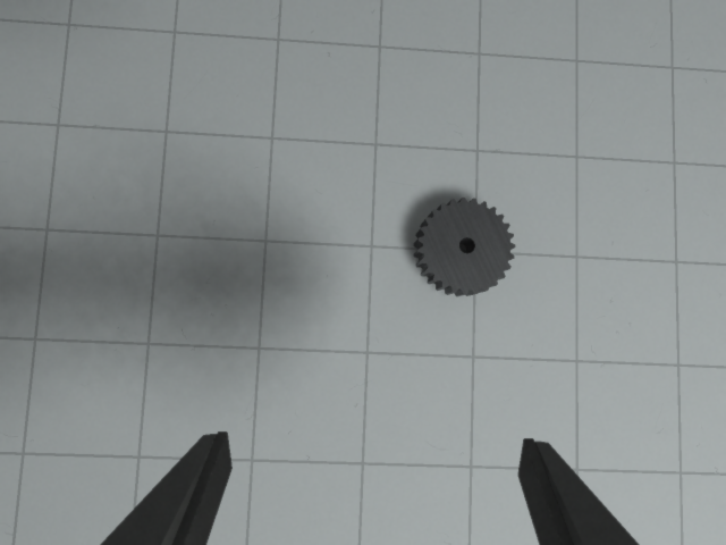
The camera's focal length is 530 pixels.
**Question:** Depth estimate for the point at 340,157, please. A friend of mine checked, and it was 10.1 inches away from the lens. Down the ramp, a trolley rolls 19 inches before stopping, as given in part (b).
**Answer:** 10.1 inches

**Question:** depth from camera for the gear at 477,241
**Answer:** 9.5 inches

